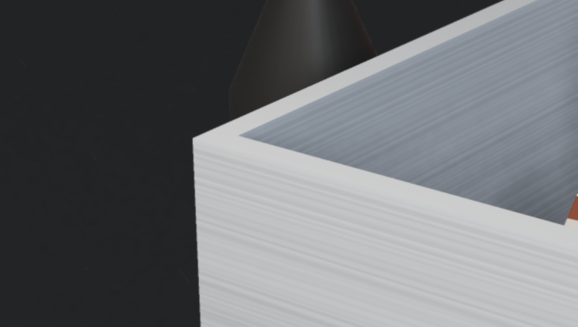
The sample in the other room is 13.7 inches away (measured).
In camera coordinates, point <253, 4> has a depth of 154.1 inches.
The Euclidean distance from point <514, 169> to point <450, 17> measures 114.2 inches.
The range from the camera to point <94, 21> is 150.8 inches.
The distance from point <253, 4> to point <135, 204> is 40.7 inches.
